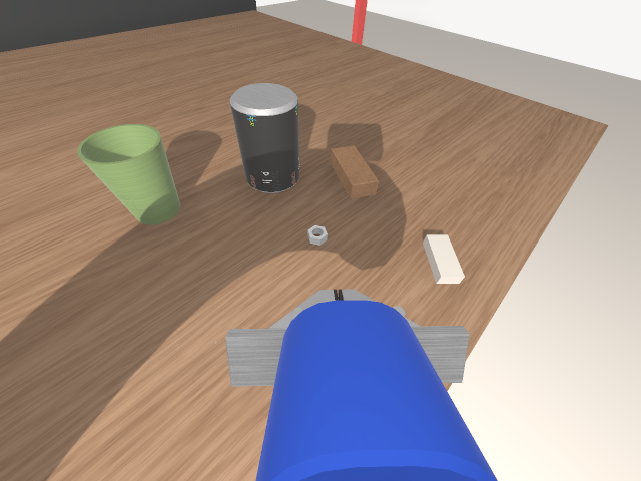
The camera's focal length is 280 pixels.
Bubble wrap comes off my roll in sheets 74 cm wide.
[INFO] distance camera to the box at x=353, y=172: 36.2 cm
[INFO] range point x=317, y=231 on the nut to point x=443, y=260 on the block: 13.8 cm
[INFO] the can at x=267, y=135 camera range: 30 cm
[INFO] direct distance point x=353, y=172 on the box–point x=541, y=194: 26.6 cm
